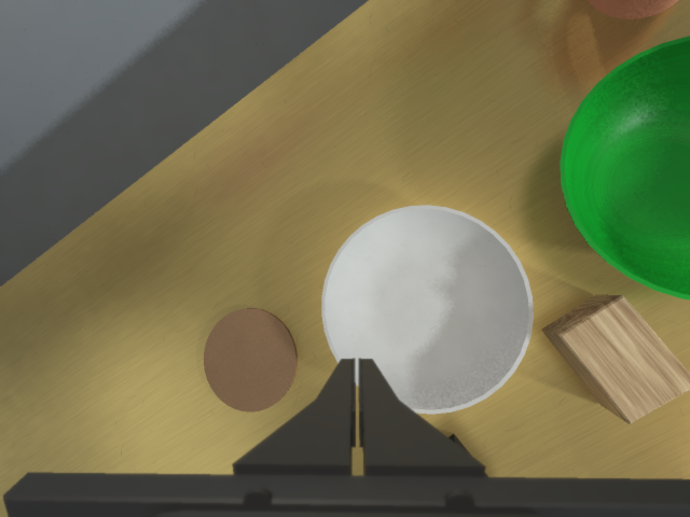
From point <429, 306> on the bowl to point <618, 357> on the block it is 12.7 cm.
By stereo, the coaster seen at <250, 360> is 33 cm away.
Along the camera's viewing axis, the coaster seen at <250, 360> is 33 cm out.
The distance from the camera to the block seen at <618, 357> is 23.1 cm.
